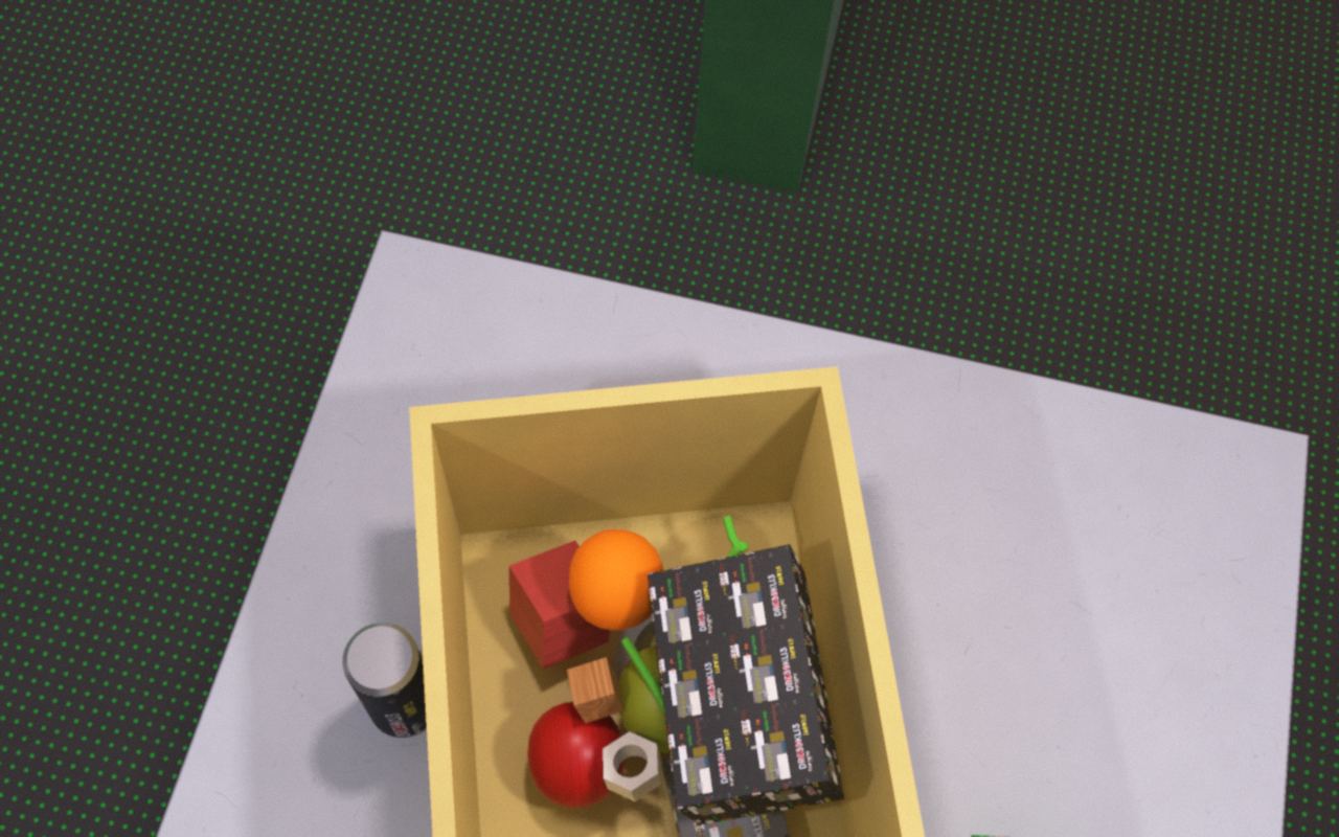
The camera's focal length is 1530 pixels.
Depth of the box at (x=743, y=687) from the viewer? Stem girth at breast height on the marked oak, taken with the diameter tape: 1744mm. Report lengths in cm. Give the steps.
True span: about 10.7 cm
Endpoints: (663, 698), (821, 671)
Apparent span = sqrt((821 - 663)^2 + (698 - 671)^2) = 160 px
Distance = focal length * true span / apparent span = 1530 * 10.7 / 160 = 102.3 cm
